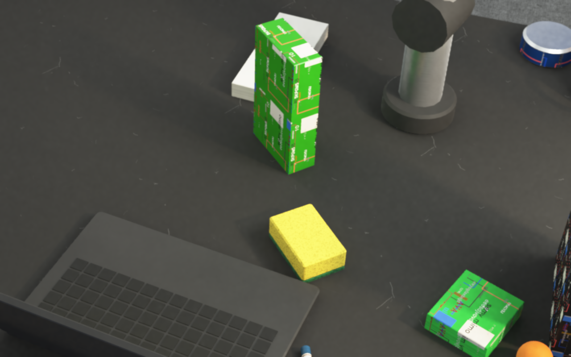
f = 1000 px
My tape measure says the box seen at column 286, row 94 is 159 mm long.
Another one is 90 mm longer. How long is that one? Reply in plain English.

That comes to 249 mm.

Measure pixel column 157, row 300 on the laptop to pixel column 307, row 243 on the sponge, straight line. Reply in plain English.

The distance from pixel column 157, row 300 on the laptop to pixel column 307, row 243 on the sponge is 153 mm.

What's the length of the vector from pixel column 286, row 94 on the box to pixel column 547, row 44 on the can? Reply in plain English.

The distance from pixel column 286, row 94 on the box to pixel column 547, row 44 on the can is 390 mm.

